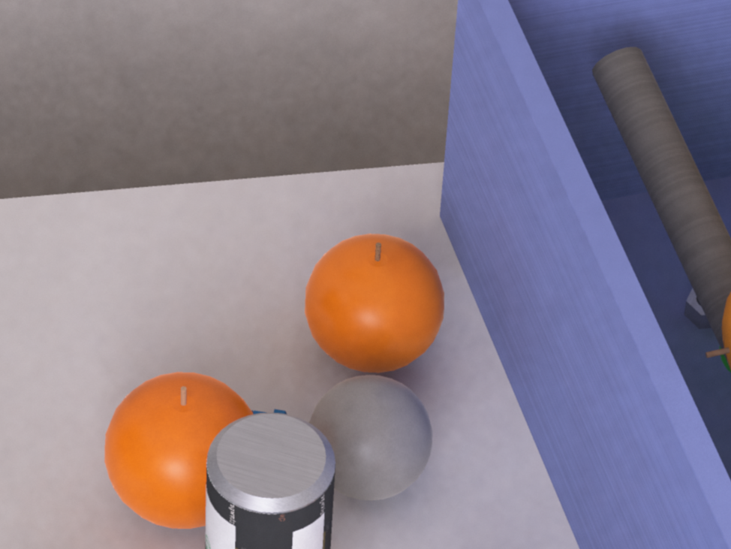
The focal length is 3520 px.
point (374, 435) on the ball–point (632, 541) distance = 13cm.
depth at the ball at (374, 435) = 156cm.
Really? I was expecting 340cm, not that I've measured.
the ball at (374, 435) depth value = 156cm.
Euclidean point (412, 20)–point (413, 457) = 48cm.
